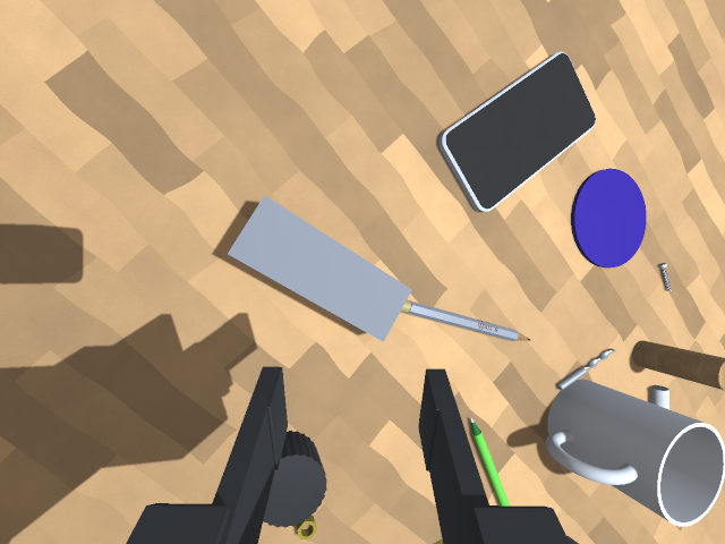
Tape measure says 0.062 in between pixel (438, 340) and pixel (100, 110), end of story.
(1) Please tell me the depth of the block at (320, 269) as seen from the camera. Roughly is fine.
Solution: Roughly 9 in.
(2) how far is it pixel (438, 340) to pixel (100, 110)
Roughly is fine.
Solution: 0.062 in can't be right. It looks like about 11 in.
